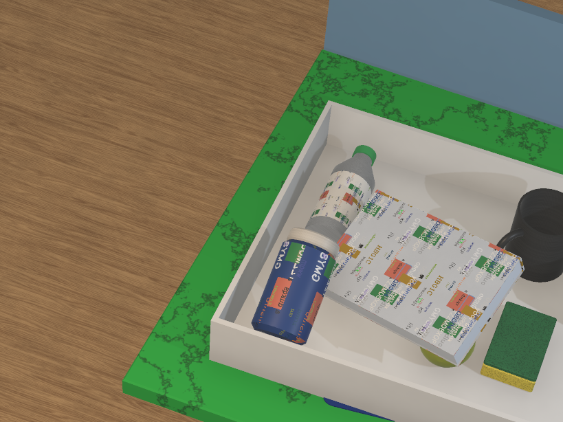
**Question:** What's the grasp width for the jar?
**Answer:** About 0.07 metres.

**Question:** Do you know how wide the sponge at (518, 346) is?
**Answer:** About 0.07 metres.

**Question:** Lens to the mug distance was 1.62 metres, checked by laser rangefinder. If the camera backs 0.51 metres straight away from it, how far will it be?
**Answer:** 2.13 metres.

